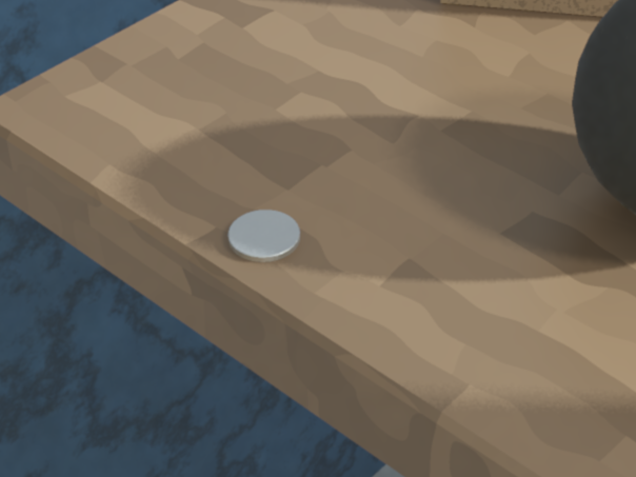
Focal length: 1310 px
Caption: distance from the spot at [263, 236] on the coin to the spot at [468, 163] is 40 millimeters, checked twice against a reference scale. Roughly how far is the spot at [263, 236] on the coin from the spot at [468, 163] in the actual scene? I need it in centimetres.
4 cm
